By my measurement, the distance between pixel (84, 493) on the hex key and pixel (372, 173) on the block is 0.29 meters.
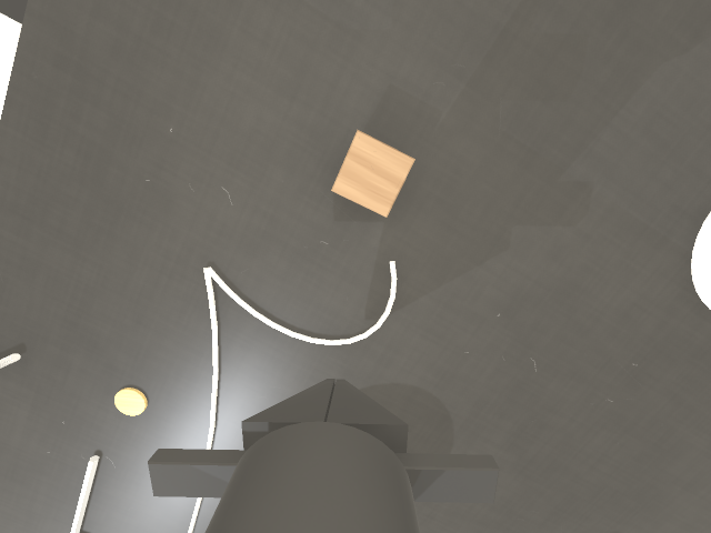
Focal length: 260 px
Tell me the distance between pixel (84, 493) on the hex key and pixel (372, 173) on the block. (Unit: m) 0.29 meters
